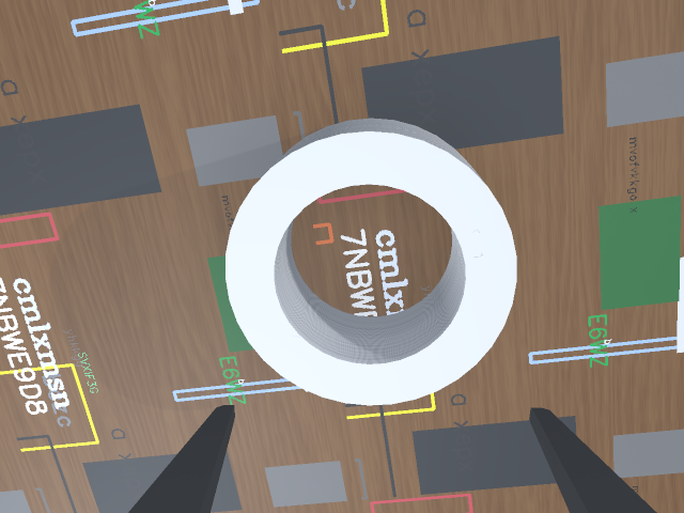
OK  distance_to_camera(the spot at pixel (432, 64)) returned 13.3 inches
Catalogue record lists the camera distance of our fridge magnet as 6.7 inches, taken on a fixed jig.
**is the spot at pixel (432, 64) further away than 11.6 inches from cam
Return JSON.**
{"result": true}

